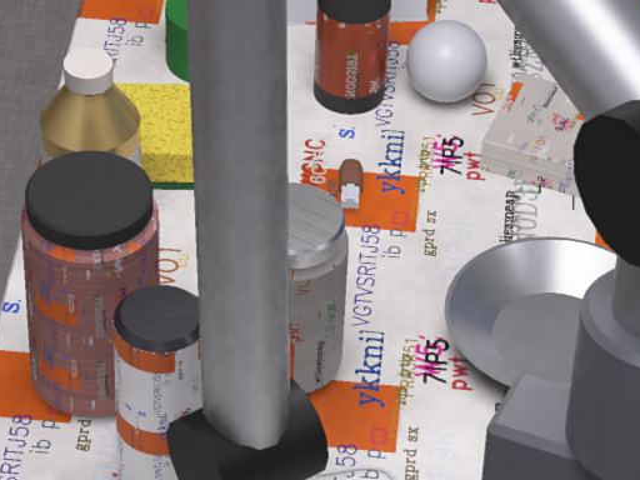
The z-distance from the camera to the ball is 5 ft.
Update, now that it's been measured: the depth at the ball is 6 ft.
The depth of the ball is 6 ft.
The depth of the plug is 6 ft.
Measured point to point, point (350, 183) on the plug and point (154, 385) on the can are 1 ft apart.
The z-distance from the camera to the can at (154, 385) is 5 ft.
